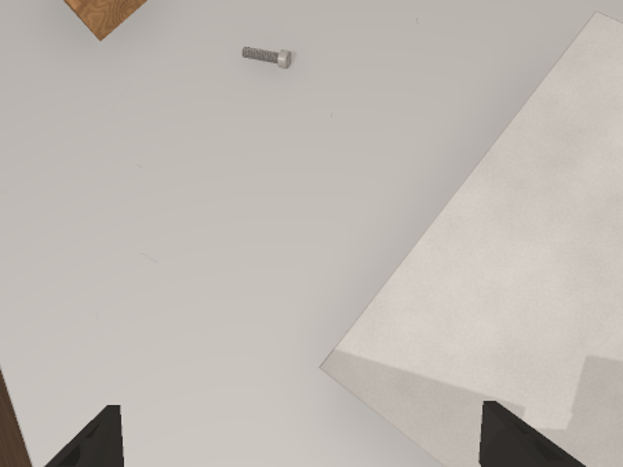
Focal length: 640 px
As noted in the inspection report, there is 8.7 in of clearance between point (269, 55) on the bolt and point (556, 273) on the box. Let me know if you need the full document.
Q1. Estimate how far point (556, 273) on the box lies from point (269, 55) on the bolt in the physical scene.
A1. 8.7 in.

